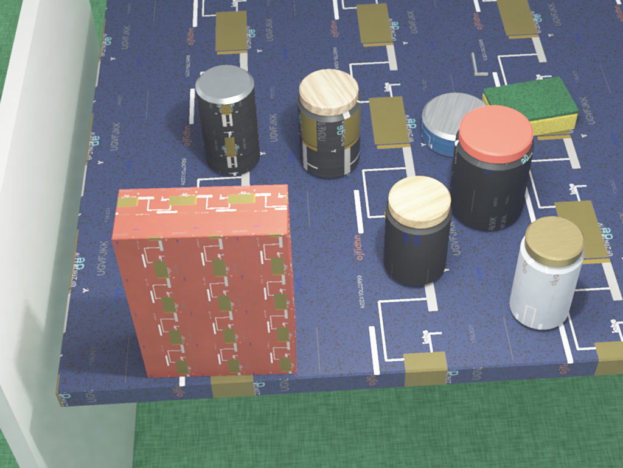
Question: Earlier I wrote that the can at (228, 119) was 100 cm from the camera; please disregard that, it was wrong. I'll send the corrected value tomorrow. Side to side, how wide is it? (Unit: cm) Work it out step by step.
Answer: Depth ~ 116.9 cm
Opposite edges: (201, 123), (256, 118)
Size in pixels = sqrt((256 - 201)**2 + (123 - 118)**2) = 55 px
Focal length ~ 1020 px
Real size = depth * size in pixels / focal length = 116.9 * 55 / 1020 = 6.3 cm
